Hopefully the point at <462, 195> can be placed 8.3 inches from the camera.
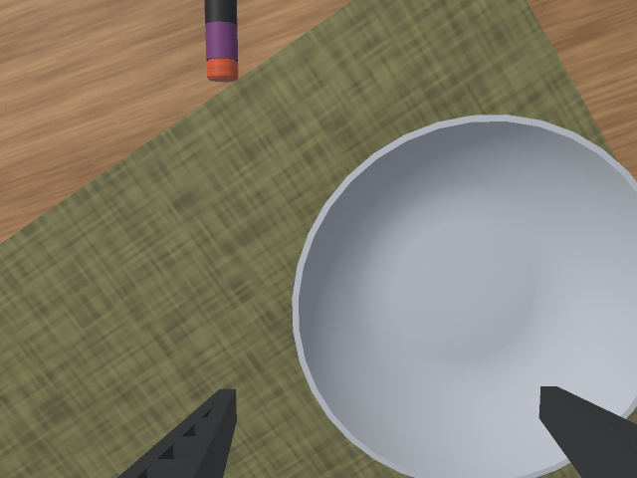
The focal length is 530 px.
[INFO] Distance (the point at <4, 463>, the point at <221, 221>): 7.5 inches.
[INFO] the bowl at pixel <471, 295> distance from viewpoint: 11.4 inches.
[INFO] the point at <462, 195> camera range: 11 inches.
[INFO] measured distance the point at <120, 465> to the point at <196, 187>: 6.6 inches.
